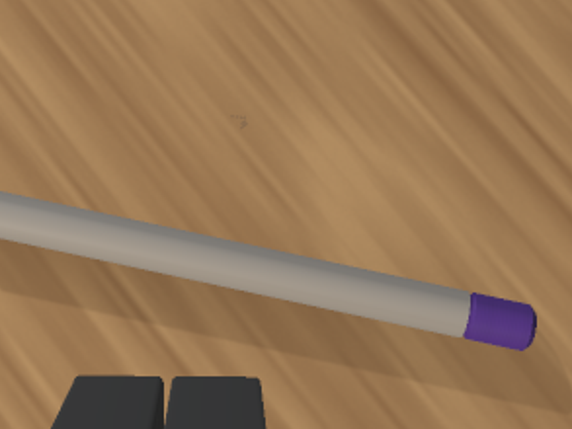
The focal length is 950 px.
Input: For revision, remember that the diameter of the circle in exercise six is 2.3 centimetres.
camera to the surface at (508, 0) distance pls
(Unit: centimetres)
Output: 17.4 centimetres
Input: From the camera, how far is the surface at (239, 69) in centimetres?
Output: 17.1 centimetres
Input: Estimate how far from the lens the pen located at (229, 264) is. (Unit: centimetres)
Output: 16 centimetres
